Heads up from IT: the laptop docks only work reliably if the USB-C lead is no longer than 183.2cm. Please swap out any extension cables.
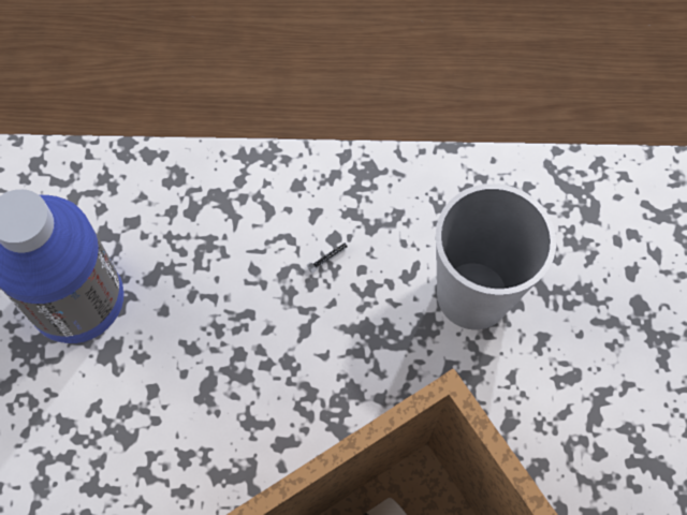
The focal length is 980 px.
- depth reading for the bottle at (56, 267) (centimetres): 51.9
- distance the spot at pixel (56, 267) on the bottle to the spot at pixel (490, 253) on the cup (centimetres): 25.7
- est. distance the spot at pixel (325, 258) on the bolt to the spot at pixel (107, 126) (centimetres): 110.7
